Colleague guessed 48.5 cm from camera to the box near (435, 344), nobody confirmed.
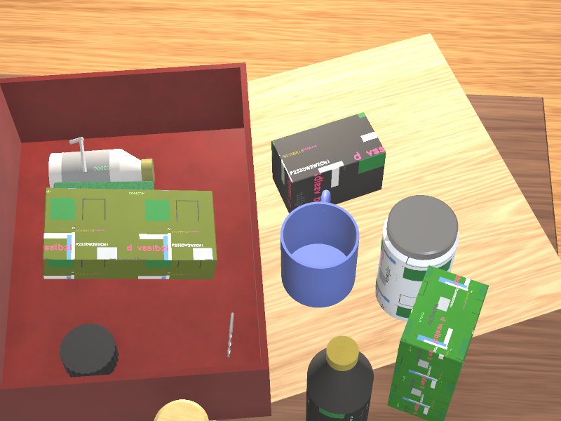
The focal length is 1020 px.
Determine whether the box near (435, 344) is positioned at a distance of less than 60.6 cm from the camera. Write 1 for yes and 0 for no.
0
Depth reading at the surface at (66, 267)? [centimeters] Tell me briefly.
Estimated at 105.4 cm.
